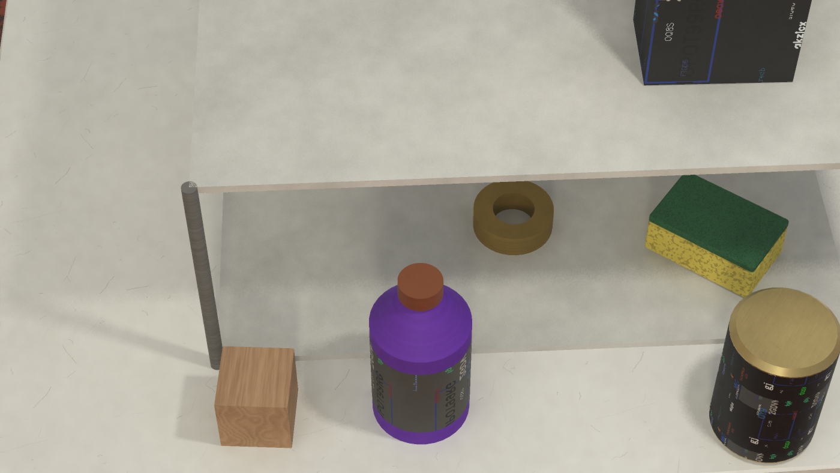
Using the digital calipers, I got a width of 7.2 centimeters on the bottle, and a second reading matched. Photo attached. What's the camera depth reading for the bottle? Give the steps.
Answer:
Real span = 7.2 cm (as stated)
Edges: (370, 353), (471, 353)
Span in the image = 471 - 370 = 101 px
Focal length: about 1660 px
Depth = focal length * real span / span in the image = 1660 * 7.2 / 101 = 118.3 cm
